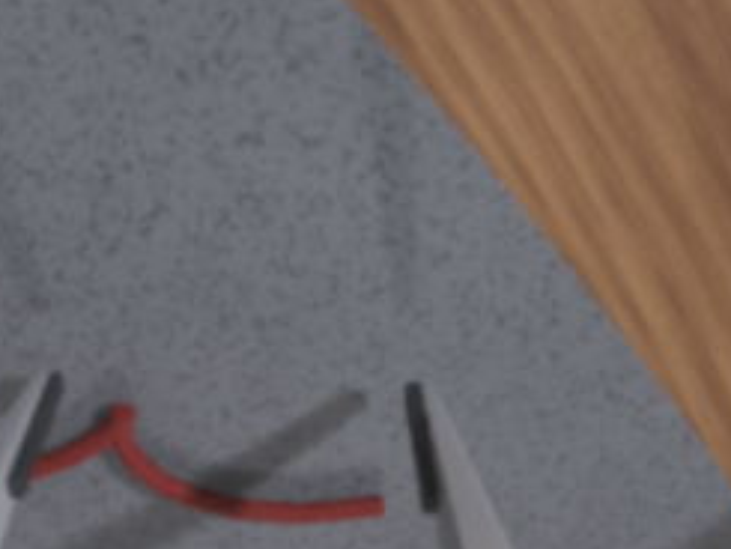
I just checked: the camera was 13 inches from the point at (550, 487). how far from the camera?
13 inches
